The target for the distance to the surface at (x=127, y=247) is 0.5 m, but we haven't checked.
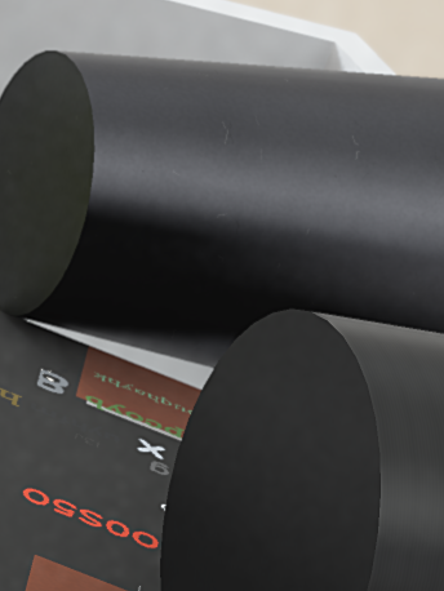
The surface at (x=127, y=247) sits 0.804 m from the camera.
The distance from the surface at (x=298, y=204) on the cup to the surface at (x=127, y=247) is 0.033 m.
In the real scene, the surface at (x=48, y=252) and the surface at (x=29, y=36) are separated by 0.159 m, point to point.
